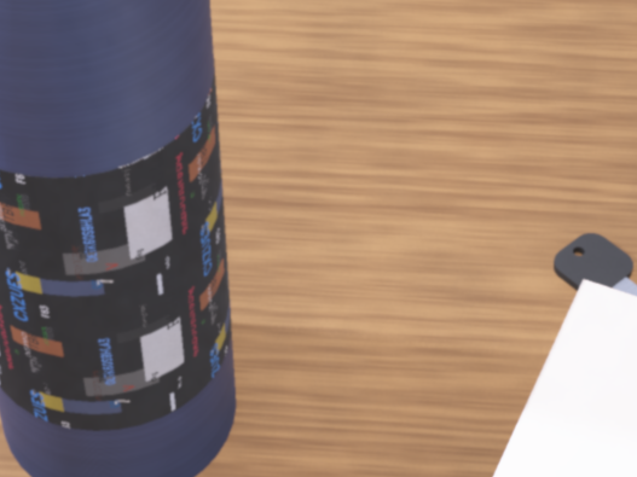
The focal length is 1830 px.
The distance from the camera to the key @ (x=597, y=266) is 62.6 cm.
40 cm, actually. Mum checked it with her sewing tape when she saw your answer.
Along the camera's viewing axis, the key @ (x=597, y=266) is 40 cm out.
